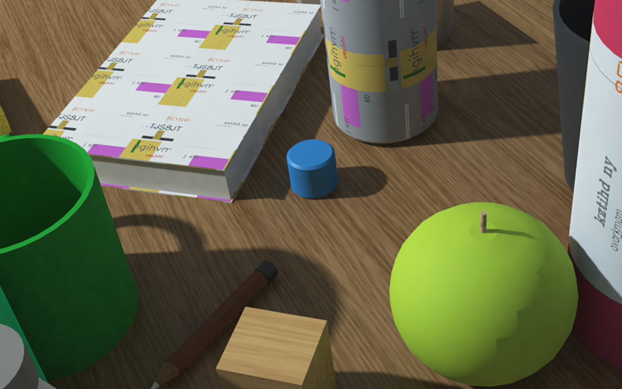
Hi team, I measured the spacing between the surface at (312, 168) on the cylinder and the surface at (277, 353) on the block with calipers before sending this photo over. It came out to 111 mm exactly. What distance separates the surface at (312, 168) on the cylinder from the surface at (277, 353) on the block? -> 111 mm
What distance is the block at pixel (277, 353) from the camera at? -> about 273 mm
